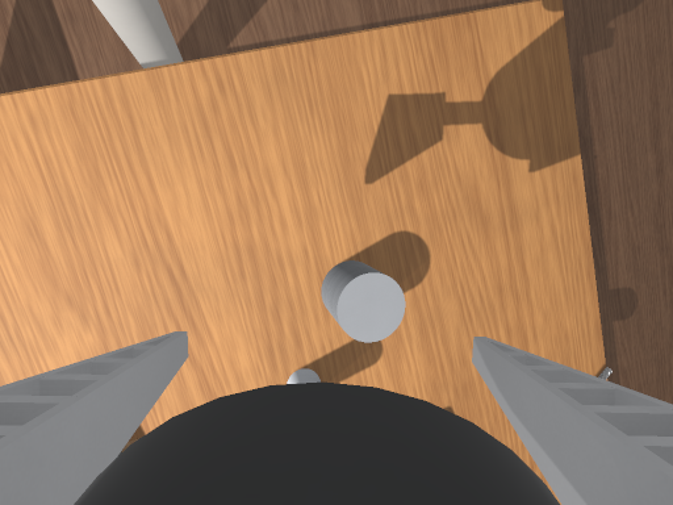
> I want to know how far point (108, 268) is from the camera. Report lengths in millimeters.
About 254 mm from the camera.
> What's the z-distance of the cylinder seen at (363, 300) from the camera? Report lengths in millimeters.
Estimated at 244 mm.
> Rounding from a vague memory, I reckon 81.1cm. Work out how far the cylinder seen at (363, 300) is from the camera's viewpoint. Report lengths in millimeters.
About 244 mm.
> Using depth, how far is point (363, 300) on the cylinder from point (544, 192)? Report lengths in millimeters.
Roughly 187 mm in a straight line.
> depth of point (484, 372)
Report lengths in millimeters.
Close to 124 mm.
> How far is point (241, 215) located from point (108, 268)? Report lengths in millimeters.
I'd say 90 mm.
